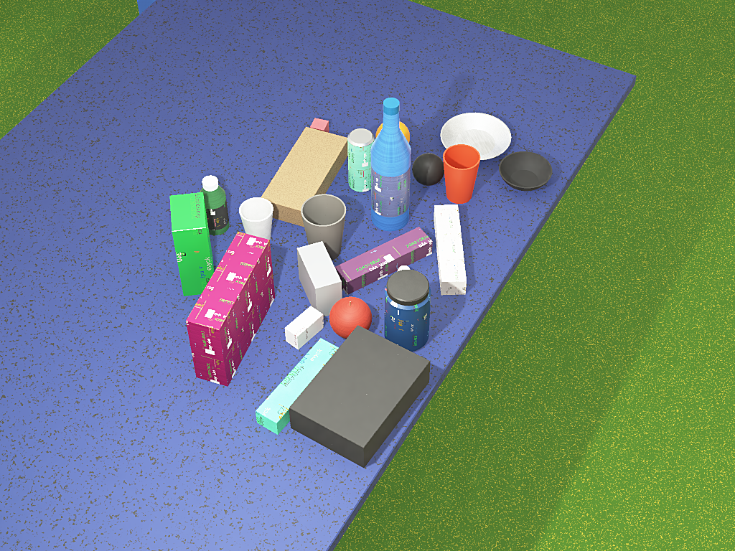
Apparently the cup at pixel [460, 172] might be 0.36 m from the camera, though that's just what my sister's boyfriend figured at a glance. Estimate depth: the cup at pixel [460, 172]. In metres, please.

2.43 m

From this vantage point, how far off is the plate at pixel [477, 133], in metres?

2.65 m

